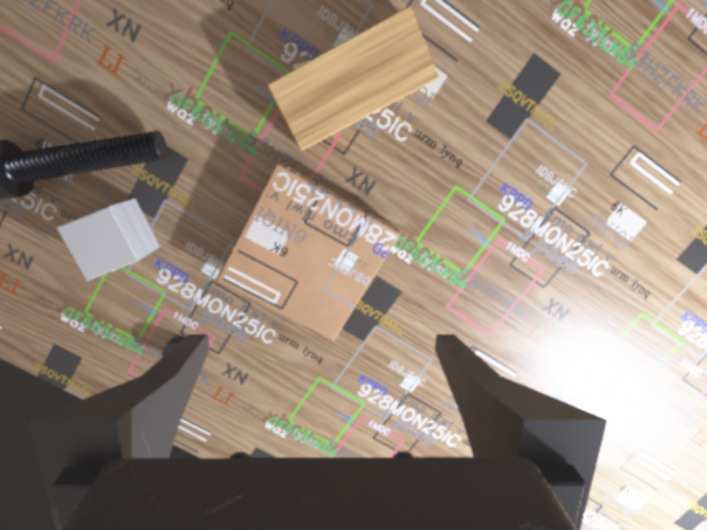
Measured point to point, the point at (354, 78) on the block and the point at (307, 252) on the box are 11.7 cm apart.
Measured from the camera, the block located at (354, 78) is 26.2 cm away.
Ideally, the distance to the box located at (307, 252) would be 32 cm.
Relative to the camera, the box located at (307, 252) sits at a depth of 29.7 cm.
